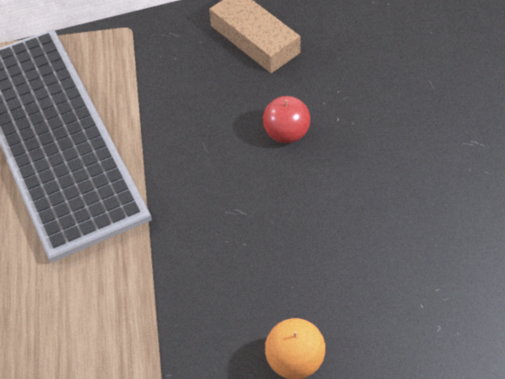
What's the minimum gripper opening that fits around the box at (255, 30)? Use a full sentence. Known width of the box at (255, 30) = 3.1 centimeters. The width of the box at (255, 30) is 3.1 centimeters.
